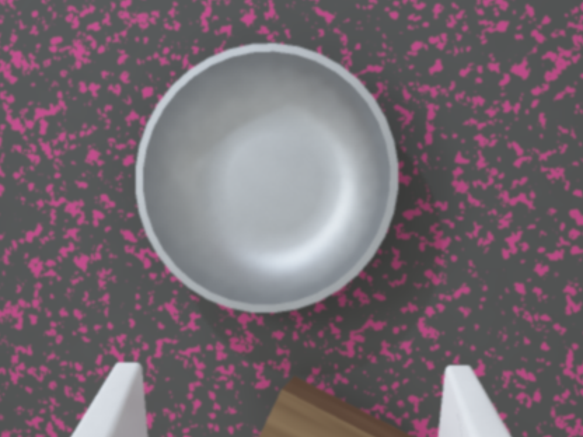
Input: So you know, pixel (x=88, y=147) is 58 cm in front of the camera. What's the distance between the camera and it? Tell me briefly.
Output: 58 cm from the camera.
